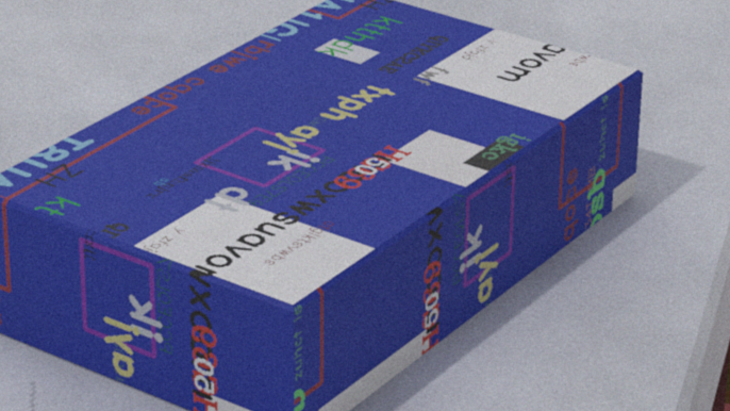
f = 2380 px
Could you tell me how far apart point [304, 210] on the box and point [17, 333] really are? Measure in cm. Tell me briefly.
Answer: The distance is about 5.8 centimetres.
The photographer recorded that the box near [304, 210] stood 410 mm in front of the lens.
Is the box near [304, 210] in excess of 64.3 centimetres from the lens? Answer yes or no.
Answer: no
